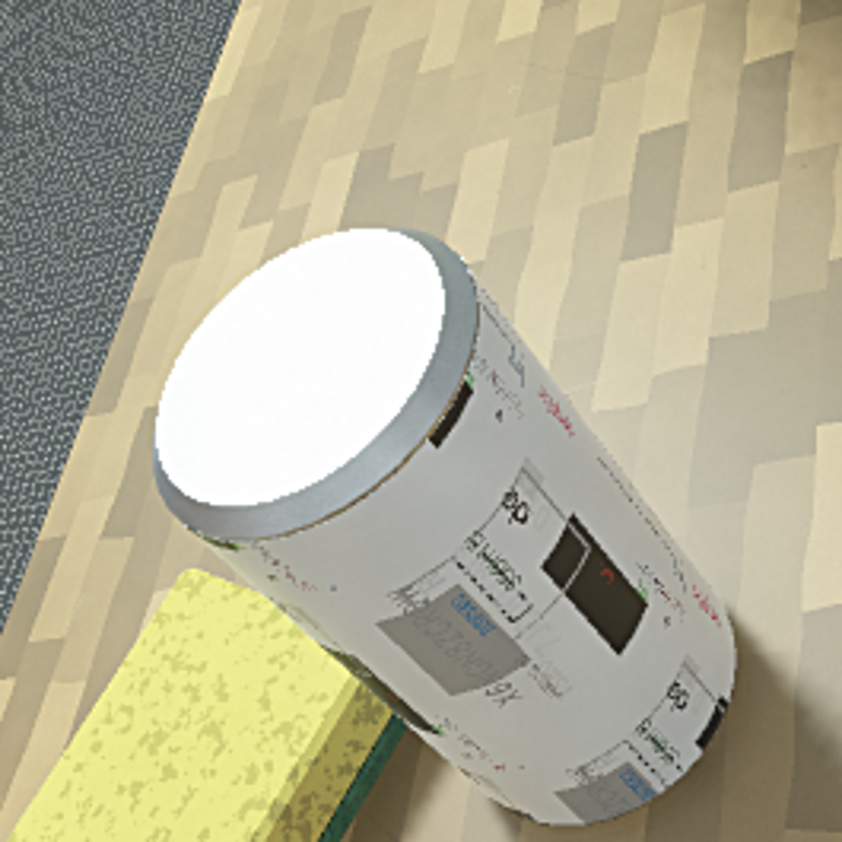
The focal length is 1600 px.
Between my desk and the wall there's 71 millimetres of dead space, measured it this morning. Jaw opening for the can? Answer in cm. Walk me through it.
Distance: about 28.4 cm
Edge pixels: (334, 656), (577, 414)
Size in pixels = sqrt((577 - 334)^2 + (656 - 414)^2) = 343 px
Actual size = distance * size in pixels / focal length = 28.4 * 343 / 1600 = 6.1 cm
